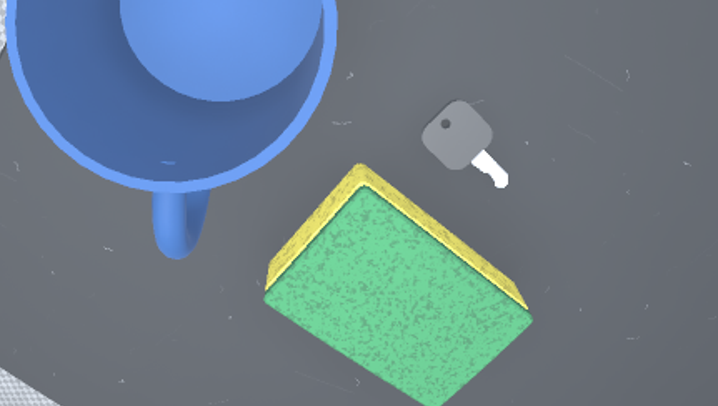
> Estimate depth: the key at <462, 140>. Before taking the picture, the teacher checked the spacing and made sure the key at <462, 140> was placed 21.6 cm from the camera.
21.6 cm
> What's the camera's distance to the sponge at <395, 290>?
20.9 cm
